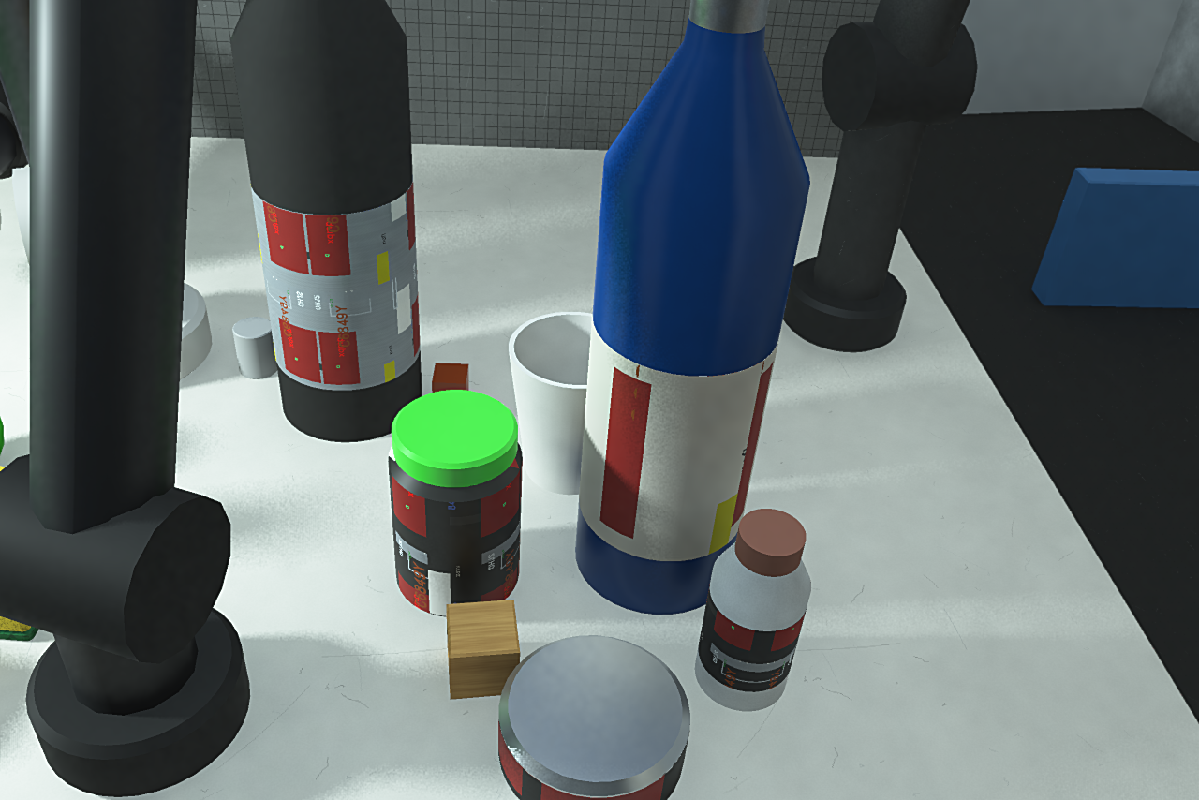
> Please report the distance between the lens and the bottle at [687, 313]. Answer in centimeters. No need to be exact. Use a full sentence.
The bottle at [687, 313] has a depth from the camera of 45 cm.
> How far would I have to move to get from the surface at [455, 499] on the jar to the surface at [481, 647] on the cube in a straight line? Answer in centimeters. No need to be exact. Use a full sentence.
The vector from the surface at [455, 499] on the jar to the surface at [481, 647] on the cube has a length of 7 cm.
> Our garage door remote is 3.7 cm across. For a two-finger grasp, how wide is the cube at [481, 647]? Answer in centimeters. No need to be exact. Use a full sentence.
Width-wise, the cube at [481, 647] comes in at 3 cm.
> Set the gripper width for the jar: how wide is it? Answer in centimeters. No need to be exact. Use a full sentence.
The true width of the jar is 6 cm.
